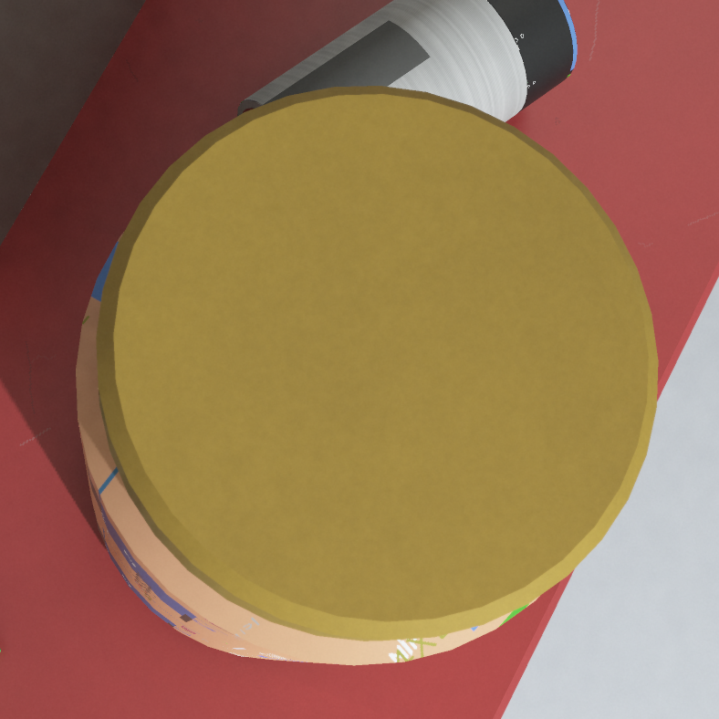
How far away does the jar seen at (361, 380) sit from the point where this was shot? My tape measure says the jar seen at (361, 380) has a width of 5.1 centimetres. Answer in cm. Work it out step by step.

Physical span ≈ 5.1 cm (your figure)
Edges: (76, 375), (657, 375)
Span in the image = 657 - 76 = 581 px
Focal length ≈ 1280 px
Distance = focal length · physical span / span in the image = 1280 · 5.1 / 581 = 11.2 cm
